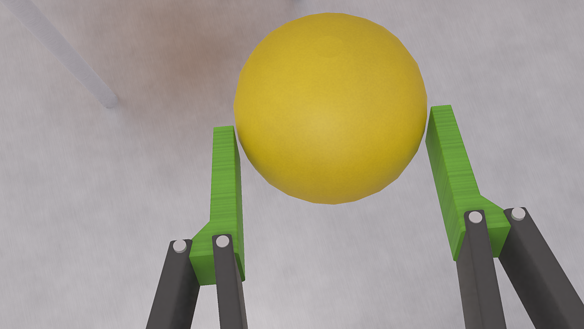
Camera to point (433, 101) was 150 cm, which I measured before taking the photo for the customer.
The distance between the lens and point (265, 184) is 147 cm.
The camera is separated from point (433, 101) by 150 cm.
